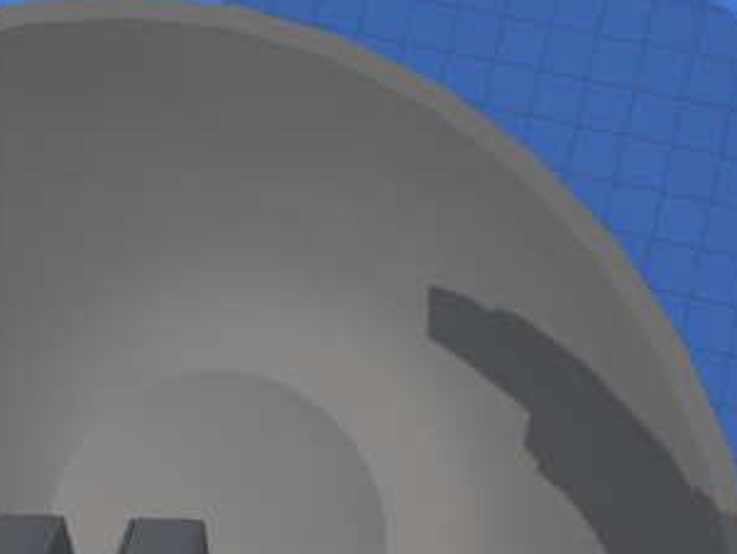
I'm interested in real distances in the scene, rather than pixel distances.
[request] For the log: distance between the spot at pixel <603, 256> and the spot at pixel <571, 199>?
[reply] 0.3 in.
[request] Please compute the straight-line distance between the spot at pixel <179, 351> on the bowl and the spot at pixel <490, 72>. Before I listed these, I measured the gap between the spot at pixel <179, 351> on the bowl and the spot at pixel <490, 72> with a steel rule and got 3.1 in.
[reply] 3.1 in.
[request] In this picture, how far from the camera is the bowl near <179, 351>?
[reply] 6.3 in.
